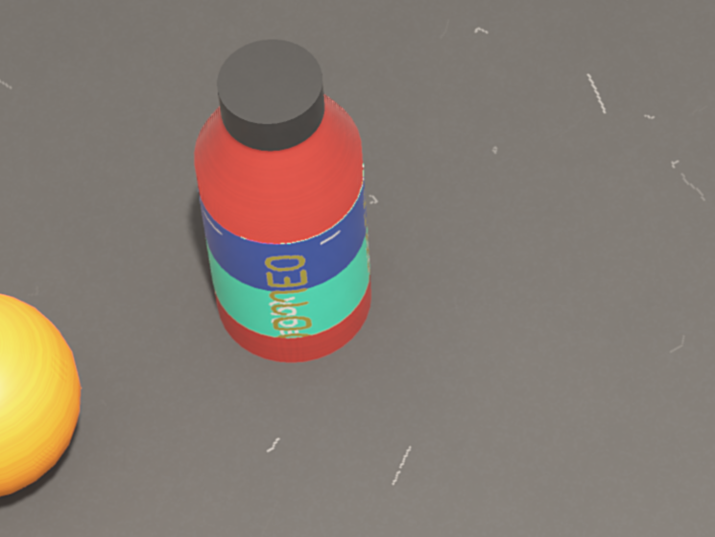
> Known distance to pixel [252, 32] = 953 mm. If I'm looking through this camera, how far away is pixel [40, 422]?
approx. 814 mm
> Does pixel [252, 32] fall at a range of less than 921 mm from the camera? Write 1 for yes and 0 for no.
0
